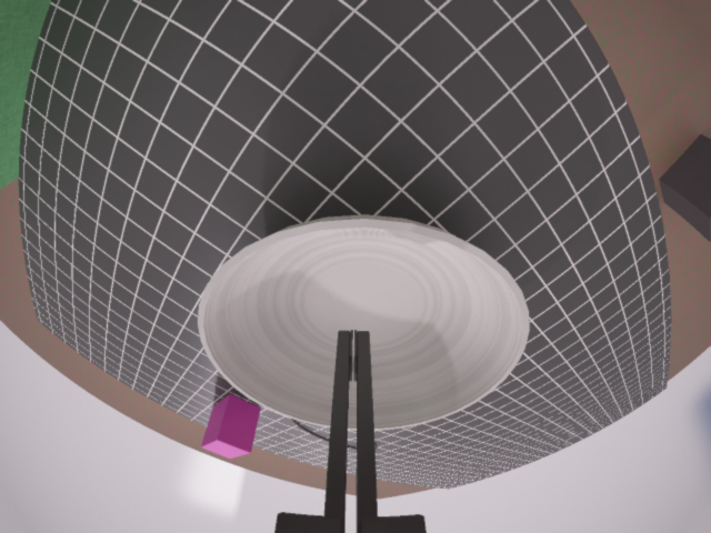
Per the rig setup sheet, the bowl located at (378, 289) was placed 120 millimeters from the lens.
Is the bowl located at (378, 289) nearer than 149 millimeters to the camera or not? yes
